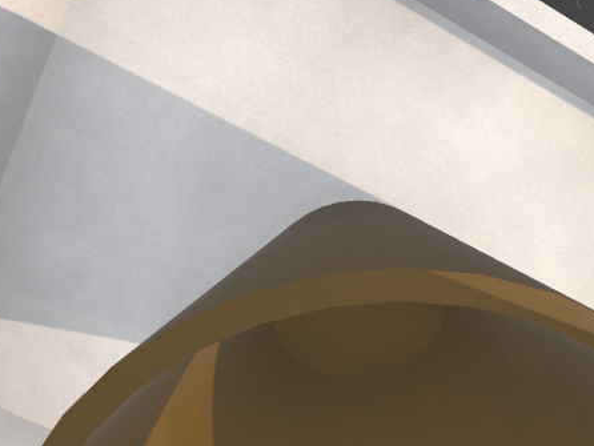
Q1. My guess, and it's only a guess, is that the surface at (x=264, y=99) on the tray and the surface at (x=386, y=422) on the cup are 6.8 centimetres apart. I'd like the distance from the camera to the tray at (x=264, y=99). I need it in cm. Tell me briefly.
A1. The depth at the tray at (x=264, y=99) is 11.1 centimetres.

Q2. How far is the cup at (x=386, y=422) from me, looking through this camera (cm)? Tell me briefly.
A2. The cup at (x=386, y=422) is at a depth of 11 centimetres.

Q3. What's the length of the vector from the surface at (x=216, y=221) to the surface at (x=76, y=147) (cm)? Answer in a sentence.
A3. A straight line from the surface at (x=216, y=221) to the surface at (x=76, y=147) would be 3.9 centimetres long.

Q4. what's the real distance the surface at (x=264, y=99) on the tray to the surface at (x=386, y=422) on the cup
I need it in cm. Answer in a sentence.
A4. Between the surface at (x=264, y=99) on the tray and the surface at (x=386, y=422) on the cup, the distance is 8.7 centimetres.

